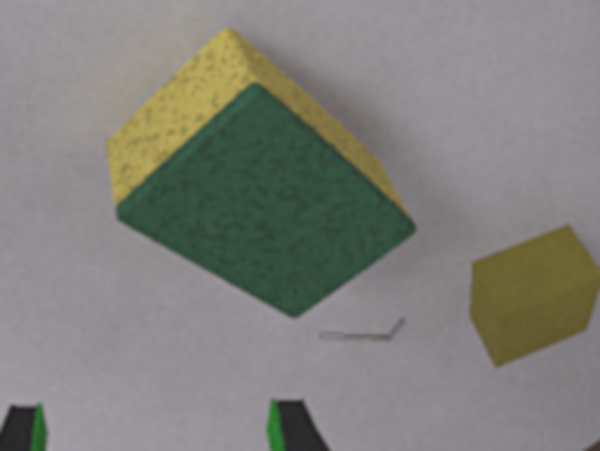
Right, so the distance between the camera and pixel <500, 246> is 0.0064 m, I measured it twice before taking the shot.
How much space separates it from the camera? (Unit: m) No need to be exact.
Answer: 0.0064 m can't be right. It looks like about 0.34 m.
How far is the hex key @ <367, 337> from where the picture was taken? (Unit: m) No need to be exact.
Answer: Its depth is about 0.36 m.
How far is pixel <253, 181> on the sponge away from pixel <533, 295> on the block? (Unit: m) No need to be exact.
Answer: They're about 0.18 m apart.
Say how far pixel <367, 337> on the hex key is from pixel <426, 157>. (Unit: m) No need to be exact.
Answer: It comes to 0.12 m.
